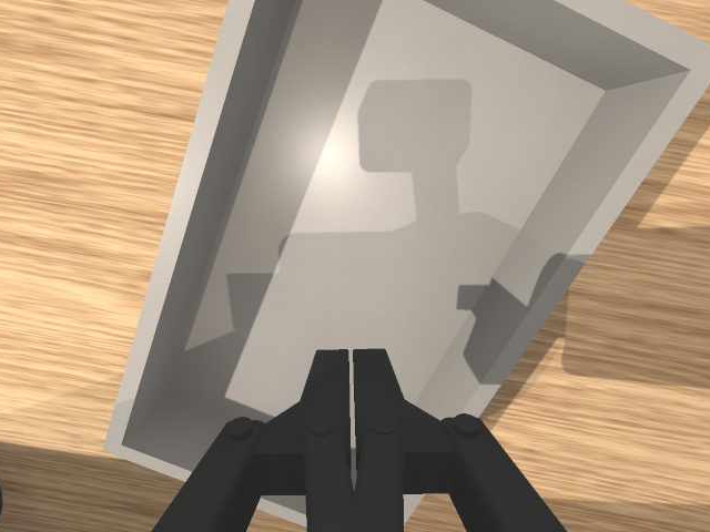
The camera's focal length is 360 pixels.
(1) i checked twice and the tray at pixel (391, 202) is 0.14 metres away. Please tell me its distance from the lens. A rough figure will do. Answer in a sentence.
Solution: The camera sees the tray at pixel (391, 202) at a depth of 0.14 metres.
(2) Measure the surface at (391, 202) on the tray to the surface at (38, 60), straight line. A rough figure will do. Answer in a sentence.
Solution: The vector from the surface at (391, 202) on the tray to the surface at (38, 60) has a length of 0.14 metres.
